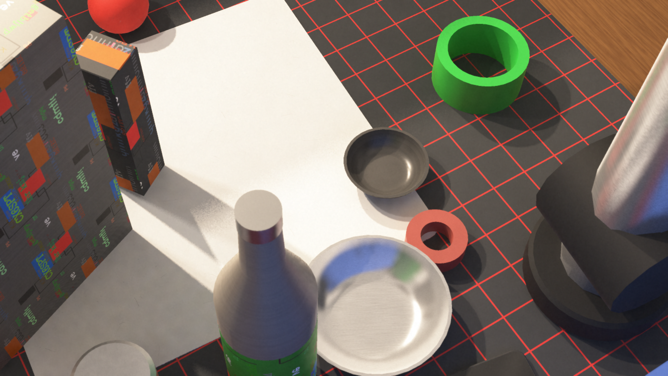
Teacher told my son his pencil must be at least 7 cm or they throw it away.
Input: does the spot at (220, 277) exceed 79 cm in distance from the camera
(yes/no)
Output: No.
